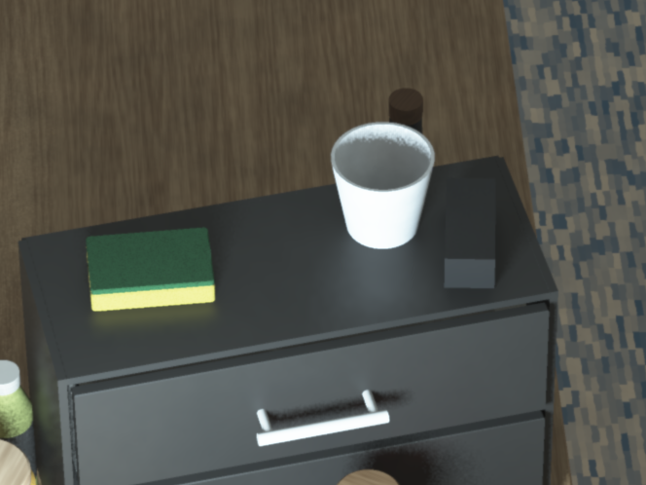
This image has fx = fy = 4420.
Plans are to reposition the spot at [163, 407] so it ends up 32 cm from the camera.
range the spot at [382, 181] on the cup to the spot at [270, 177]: 44 cm.
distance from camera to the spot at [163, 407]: 370 cm.
